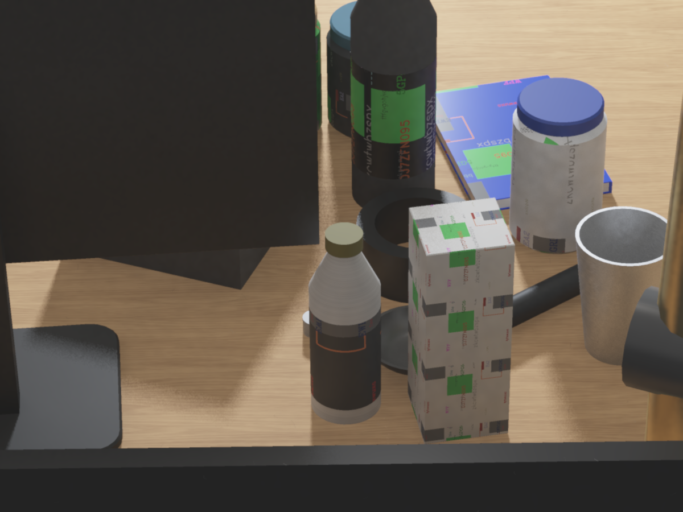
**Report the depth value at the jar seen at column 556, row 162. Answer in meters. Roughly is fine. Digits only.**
2.2

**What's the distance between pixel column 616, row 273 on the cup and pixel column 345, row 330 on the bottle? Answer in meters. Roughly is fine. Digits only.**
0.2

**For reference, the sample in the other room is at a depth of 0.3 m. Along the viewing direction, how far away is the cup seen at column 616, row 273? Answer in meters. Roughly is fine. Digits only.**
2.1

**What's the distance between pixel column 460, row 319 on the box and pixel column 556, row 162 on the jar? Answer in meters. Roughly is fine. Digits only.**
0.3

